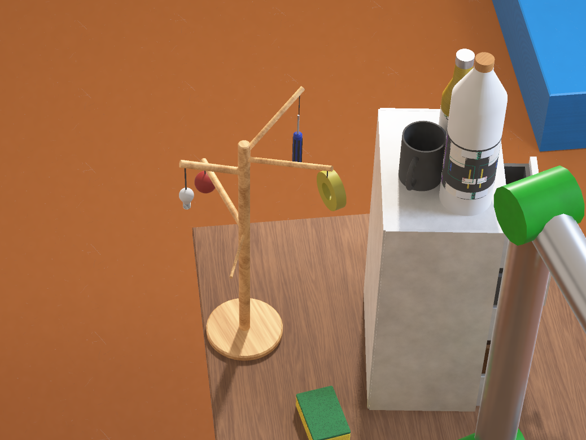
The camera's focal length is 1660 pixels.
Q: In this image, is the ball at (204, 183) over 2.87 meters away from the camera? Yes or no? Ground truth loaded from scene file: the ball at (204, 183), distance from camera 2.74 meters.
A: no
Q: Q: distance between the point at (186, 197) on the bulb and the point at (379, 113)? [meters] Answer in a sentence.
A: I get 0.33 meters.
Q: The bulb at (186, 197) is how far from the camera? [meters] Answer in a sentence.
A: The camera is 2.55 meters from the bulb at (186, 197).
